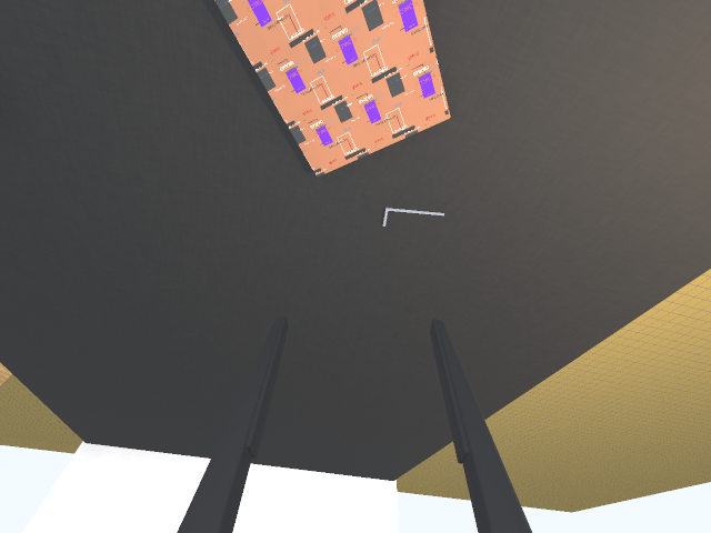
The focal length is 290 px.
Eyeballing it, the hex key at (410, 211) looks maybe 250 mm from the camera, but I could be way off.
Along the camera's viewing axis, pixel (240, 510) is 1008 mm out.
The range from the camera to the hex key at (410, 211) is 351 mm.
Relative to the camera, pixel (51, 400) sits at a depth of 786 mm.
